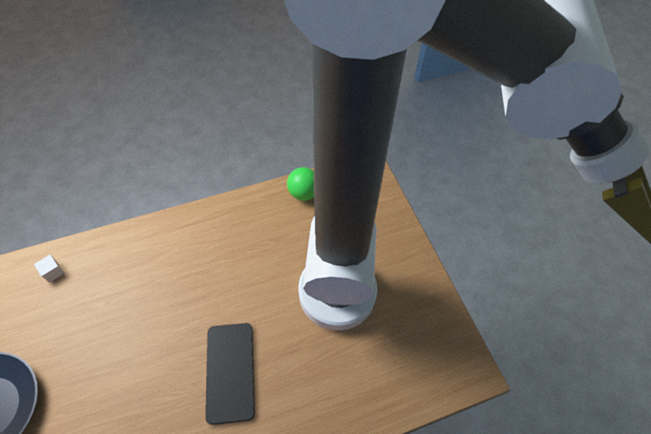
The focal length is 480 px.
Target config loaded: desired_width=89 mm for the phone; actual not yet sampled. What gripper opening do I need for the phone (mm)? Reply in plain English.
Somewhere near 77 mm.
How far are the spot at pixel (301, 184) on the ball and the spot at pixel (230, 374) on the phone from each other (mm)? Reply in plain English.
Just about 371 mm.
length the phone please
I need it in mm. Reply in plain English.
Roughly 159 mm.
